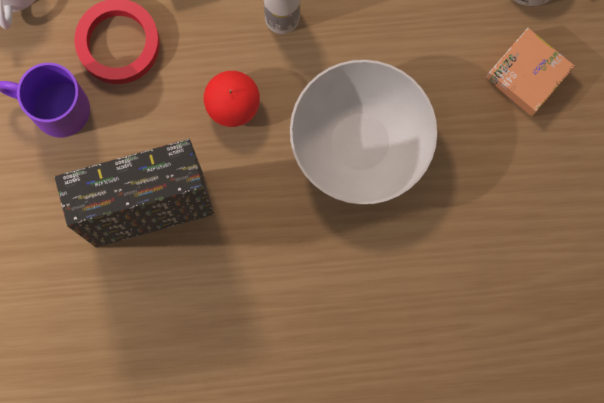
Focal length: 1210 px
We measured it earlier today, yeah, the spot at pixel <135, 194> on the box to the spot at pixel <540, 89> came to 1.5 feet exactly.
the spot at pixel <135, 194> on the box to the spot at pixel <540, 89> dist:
1.5 feet
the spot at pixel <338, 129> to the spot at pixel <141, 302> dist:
0.9 feet
